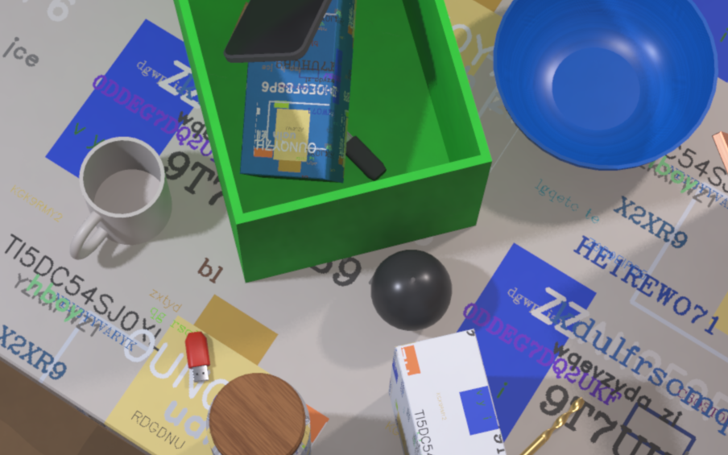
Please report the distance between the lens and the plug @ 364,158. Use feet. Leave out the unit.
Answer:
5.4
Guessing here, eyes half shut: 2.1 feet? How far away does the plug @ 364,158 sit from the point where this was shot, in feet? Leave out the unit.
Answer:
5.4
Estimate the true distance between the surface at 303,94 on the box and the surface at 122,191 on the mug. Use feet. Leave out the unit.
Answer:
0.6
